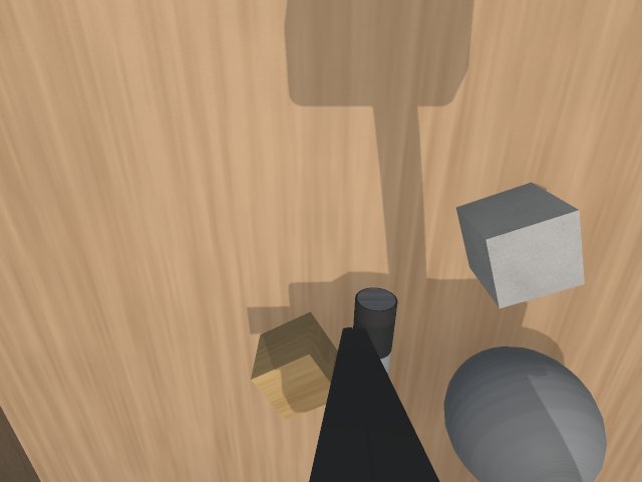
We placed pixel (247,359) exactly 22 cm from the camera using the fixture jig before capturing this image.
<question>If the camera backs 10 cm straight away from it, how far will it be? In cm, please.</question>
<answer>32</answer>
